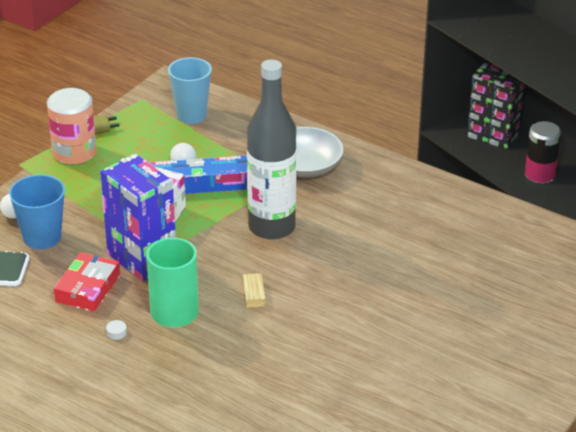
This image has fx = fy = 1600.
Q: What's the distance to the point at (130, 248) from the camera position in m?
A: The camera is separated from the point at (130, 248) by 2.43 m.
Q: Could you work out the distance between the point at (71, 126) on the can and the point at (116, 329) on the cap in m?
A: The vector from the point at (71, 126) on the can to the point at (116, 329) on the cap has a length of 0.44 m.
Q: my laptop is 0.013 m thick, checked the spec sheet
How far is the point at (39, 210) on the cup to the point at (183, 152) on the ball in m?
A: In the real scene, the point at (39, 210) on the cup and the point at (183, 152) on the ball are separated by 0.31 m, point to point.
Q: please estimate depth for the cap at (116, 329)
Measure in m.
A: The depth of the cap at (116, 329) is 2.34 m.
